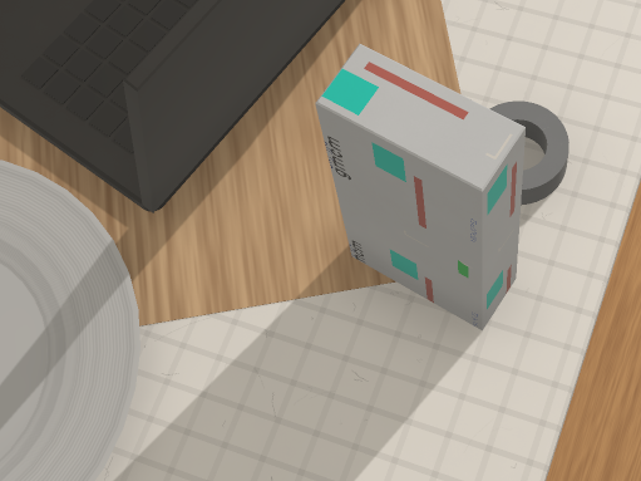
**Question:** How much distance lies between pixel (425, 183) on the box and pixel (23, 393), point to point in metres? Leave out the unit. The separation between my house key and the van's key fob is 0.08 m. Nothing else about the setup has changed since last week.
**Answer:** 0.27

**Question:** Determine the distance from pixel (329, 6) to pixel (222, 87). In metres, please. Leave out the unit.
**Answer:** 0.12

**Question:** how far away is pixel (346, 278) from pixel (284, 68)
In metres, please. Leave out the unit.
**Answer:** 0.14

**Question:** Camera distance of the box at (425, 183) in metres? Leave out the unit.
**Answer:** 0.54

